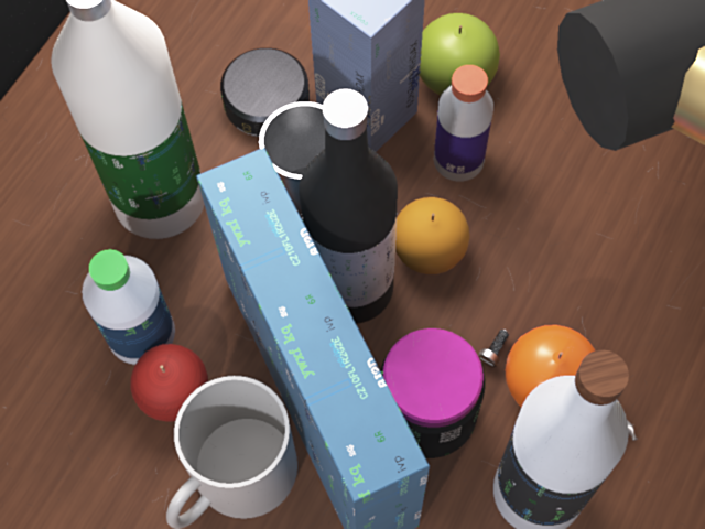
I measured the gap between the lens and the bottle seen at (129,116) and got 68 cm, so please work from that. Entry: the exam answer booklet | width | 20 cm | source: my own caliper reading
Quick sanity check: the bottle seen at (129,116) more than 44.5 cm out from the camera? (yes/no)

yes

